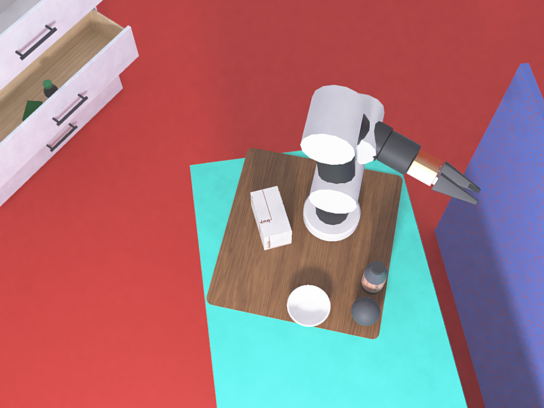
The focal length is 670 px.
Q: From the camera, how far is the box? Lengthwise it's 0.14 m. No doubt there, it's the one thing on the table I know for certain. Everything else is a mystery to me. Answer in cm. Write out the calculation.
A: Physical span = 14.0 cm (given)
Endpoints: (263, 189), (279, 246)
Span in the image = sqrt((279 - 263)^2 + (246 - 189)^2) = 59 px
Depth = focal length * physical span / span in the image = 670 * 14.0 / 59 = 159.0 cm
